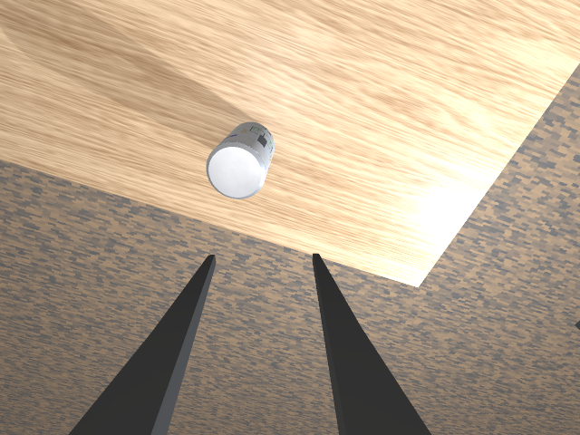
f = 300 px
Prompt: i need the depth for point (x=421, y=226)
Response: Approx. 0.481 m.

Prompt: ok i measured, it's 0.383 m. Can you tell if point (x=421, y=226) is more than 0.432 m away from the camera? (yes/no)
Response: No.

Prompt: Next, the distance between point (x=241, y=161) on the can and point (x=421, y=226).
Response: Approx. 0.256 m.

